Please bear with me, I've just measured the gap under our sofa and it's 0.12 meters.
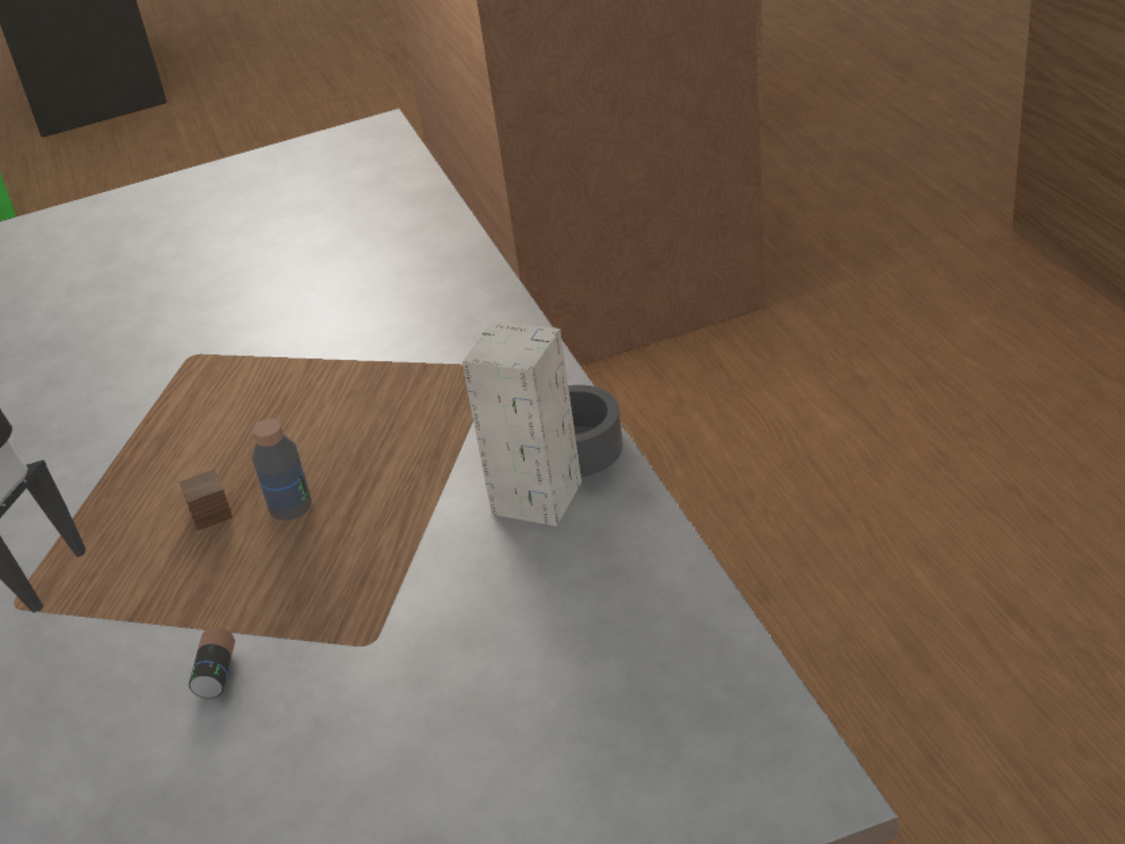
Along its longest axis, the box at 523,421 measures 0.21 meters.
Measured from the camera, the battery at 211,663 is 1.35 meters away.
